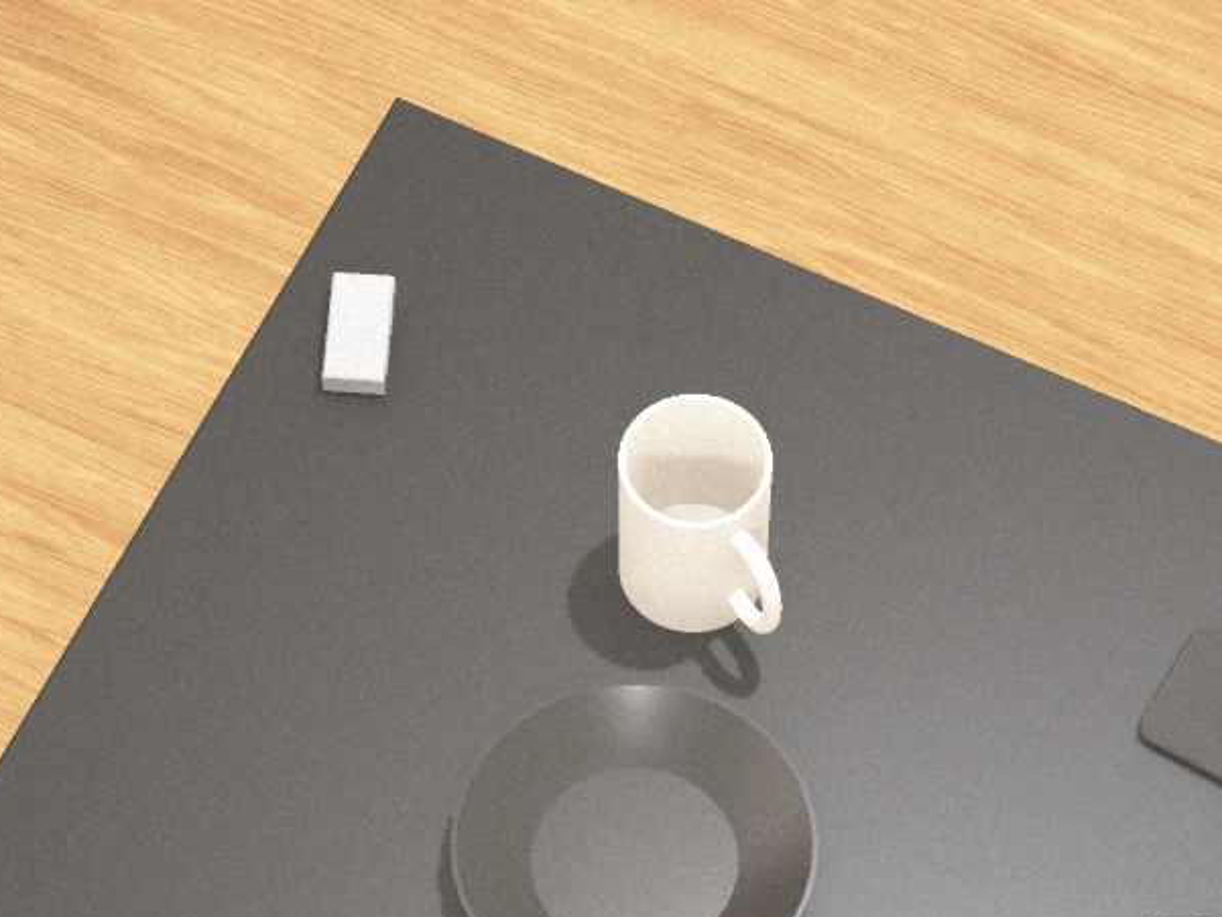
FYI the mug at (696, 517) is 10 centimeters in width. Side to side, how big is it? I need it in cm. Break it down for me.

Actual size = 10.0 cm, as given
No estimate is needed, so the answer is 10.0 cm.
